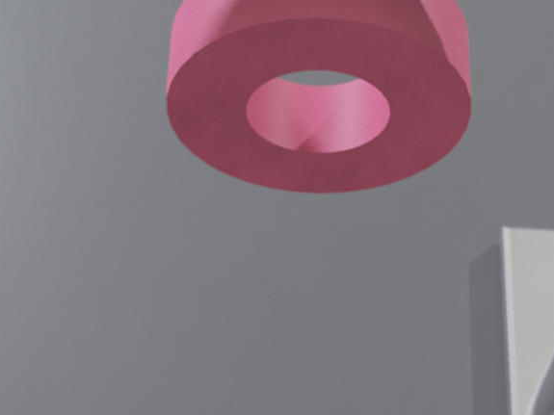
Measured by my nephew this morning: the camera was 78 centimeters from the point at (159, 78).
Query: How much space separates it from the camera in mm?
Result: That's 780 mm.
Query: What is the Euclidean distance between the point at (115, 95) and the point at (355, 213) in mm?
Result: It comes to 143 mm.
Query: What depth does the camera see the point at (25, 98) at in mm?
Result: That's 770 mm.
